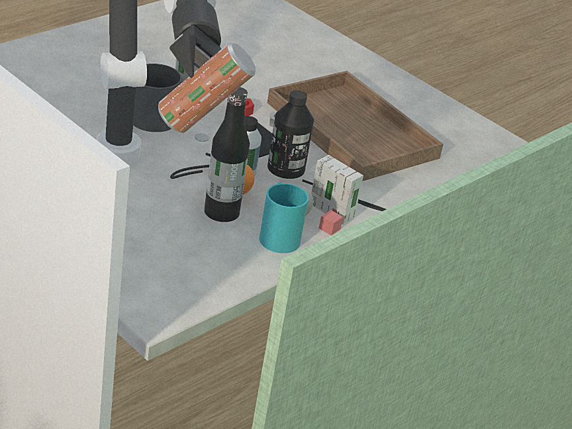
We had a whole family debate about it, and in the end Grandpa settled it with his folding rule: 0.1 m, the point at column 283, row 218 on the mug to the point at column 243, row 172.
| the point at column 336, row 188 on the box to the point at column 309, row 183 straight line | 0.1 m |
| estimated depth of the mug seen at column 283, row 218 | 1.7 m |
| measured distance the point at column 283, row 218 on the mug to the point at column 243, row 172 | 0.1 m |
